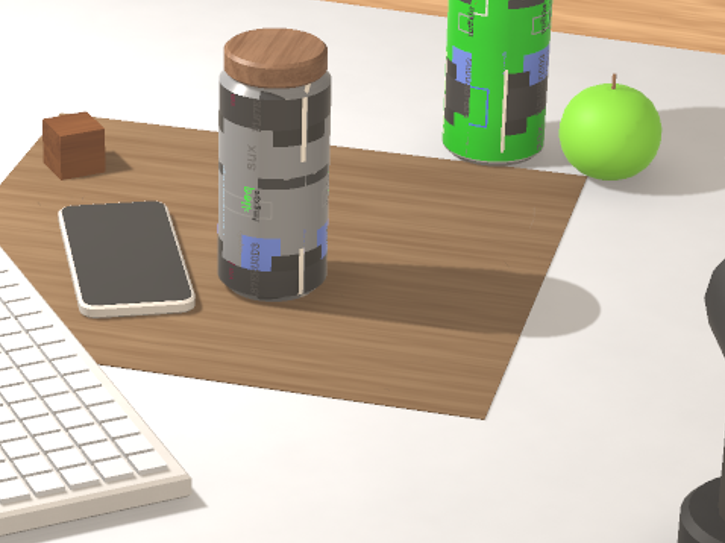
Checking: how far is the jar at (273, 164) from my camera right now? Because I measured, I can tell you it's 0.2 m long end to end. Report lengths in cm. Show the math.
Physical size: about 20.0 cm (as stated)
Edges: (275, 28), (275, 301)
Apparent size = 301 - 28 = 273 px
Focal length: about 2940 px
Distance from the camera = focal length * physical size / apparent size = 2940 * 20.0 / 273 = 215.4 cm
